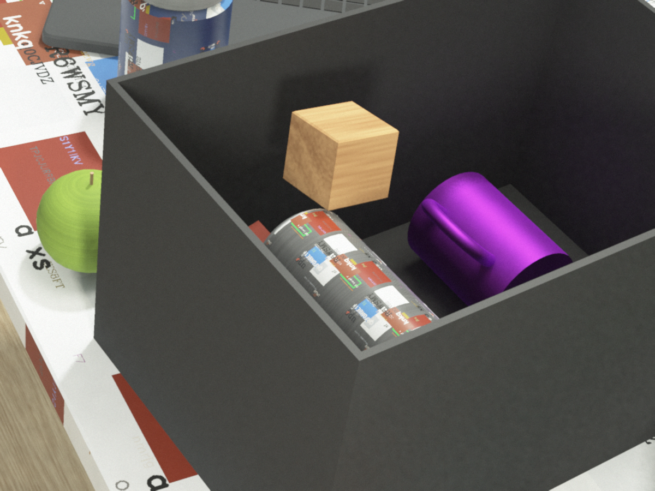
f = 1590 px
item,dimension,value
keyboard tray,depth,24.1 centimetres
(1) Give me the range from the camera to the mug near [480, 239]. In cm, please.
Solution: 111.8
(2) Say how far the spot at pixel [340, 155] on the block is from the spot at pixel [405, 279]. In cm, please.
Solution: 23.9
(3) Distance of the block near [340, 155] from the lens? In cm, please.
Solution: 95.8
